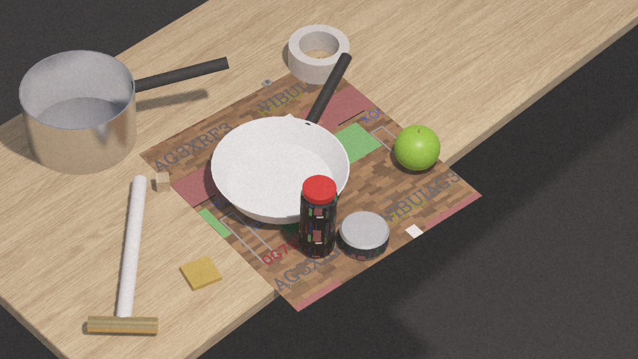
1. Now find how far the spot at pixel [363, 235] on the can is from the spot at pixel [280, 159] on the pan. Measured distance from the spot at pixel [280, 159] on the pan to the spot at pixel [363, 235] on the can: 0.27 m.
0.27 m
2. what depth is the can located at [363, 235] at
2.82 m
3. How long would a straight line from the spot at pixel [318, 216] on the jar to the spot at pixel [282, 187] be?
0.22 m
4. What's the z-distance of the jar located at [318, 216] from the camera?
2.74 m
